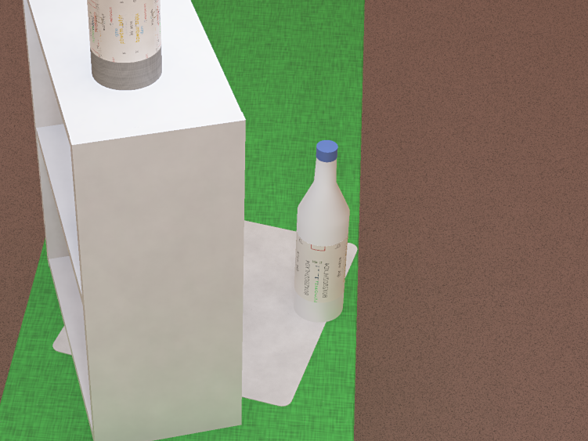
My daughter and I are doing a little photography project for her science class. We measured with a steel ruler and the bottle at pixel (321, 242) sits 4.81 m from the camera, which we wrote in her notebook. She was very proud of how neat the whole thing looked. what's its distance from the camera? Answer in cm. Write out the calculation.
Distance from the camera ≈ 481.0 cm, as given
Answer: 481.0 cm
